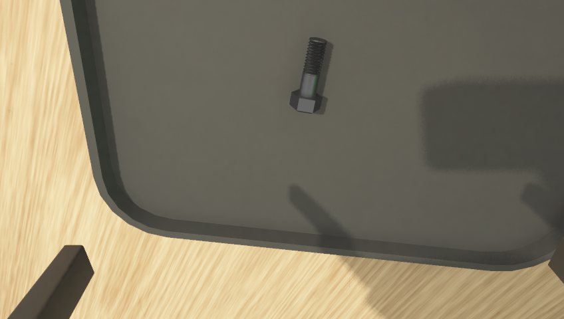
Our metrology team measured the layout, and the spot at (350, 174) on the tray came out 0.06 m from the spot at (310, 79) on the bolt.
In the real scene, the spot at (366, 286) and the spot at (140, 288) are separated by 0.153 m, point to point.
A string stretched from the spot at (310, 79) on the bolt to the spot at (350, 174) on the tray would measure 0.06 m.
